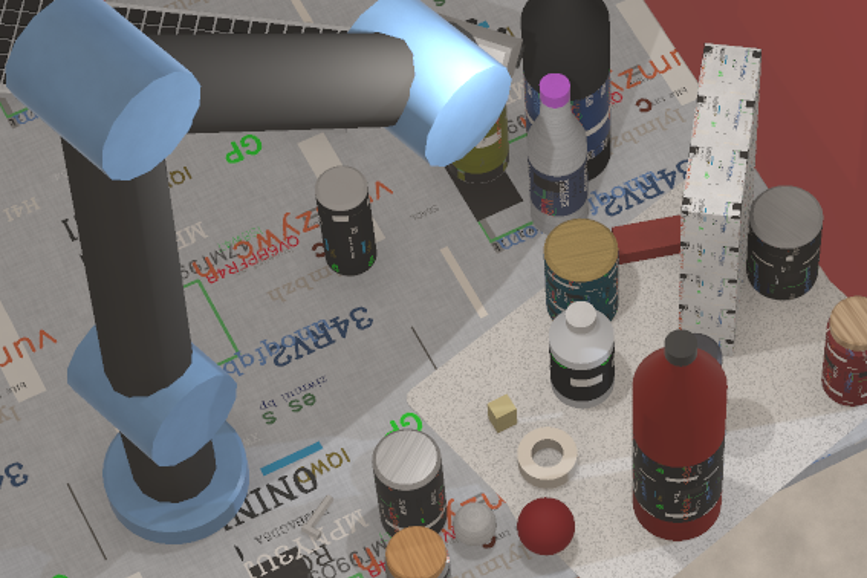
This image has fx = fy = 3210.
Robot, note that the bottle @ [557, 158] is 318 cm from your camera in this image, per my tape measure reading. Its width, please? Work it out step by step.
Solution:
Depth = 318.0 cm (given)
Opposite edges: (527, 155), (585, 153)
Size in the image = sqrt((585 - 527)^2 + (155 - 153)^2) = 58 px
Real size = depth * size in the image / focal length = 318.0 * 58 / 3210 = 5.7 cm
